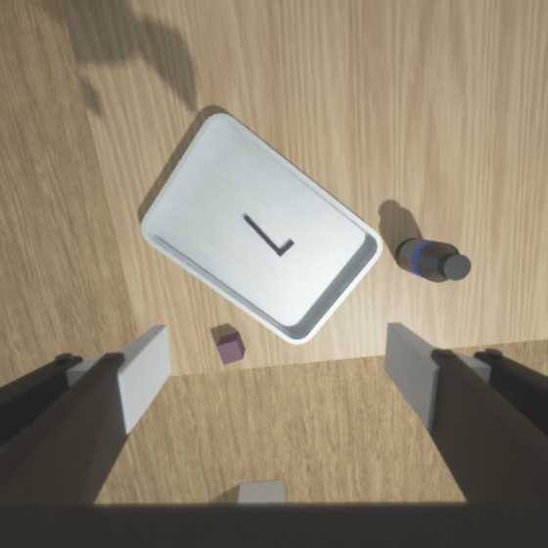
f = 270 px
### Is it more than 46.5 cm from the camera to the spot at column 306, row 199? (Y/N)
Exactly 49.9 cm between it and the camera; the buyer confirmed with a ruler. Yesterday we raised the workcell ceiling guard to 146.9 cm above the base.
Y

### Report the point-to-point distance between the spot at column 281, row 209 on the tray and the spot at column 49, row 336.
approx. 195 cm

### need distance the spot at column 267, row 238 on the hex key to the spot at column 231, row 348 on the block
approx. 22 cm

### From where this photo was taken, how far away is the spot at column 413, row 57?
approx. 45.5 cm

